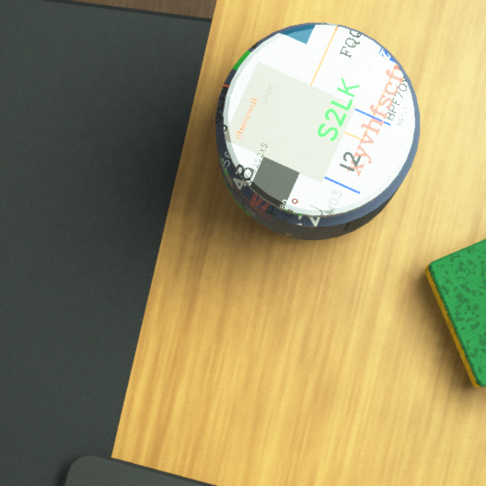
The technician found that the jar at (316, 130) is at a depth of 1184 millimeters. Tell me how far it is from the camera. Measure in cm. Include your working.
Distance ≈ 118.4 cm, as given
Answer: 118.4 cm
